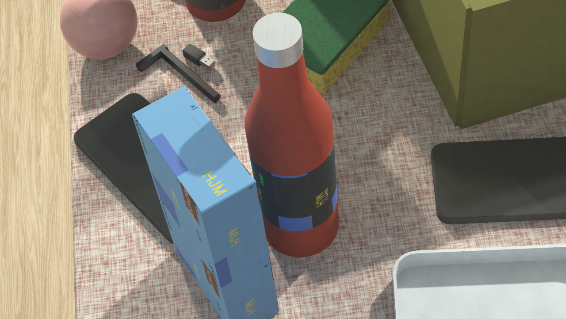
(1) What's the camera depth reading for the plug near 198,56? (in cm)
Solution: 94.3
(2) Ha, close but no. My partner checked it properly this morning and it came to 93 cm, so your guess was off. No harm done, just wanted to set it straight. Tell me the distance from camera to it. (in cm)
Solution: 93
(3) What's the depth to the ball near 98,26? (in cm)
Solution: 90
